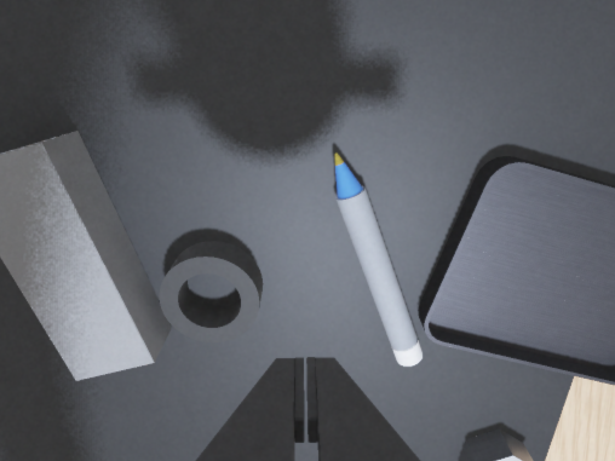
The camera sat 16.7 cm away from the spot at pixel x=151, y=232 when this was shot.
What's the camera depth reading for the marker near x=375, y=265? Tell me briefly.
16 cm from the camera.
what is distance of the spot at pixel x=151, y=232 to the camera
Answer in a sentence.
It's 16.7 cm, as stated.
